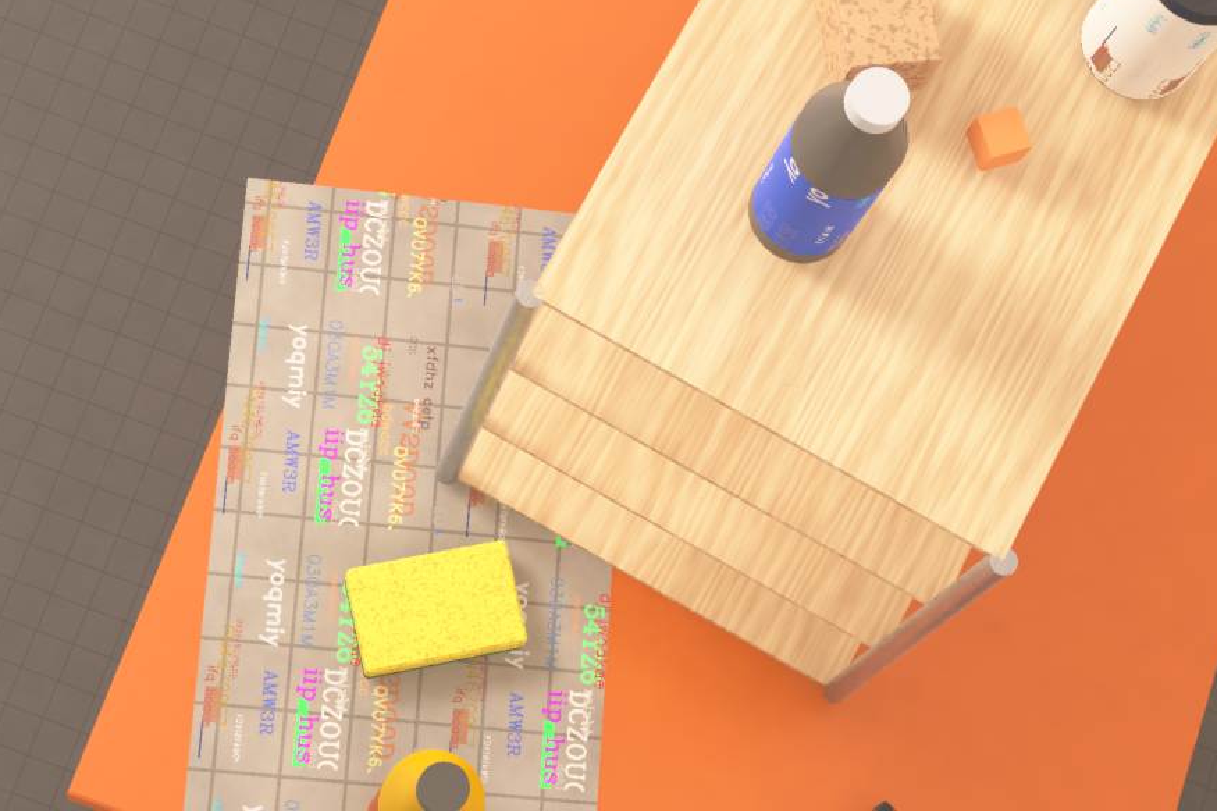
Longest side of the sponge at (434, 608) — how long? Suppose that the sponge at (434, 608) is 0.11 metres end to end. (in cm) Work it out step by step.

Real size ≈ 11.0 cm (your figure)
Answer: 11.0 cm
